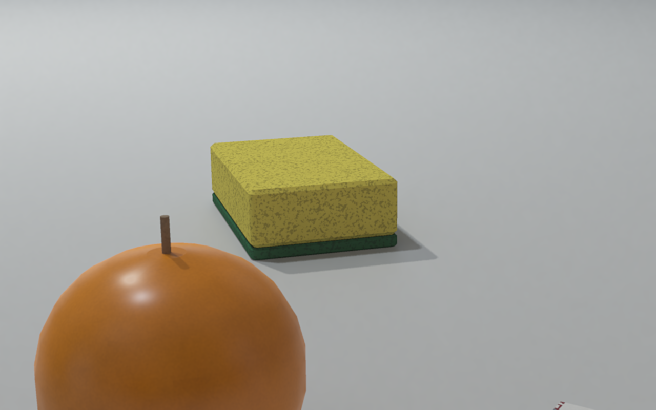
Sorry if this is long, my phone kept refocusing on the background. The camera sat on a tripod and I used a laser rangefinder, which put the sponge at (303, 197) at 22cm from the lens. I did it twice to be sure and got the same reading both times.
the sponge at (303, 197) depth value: 22cm
